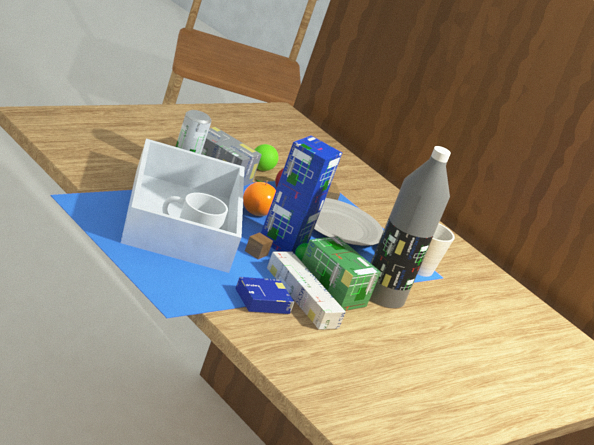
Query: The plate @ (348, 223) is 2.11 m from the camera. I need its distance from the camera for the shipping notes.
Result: 2.11 m
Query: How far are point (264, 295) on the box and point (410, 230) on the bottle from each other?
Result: approximately 0.23 m
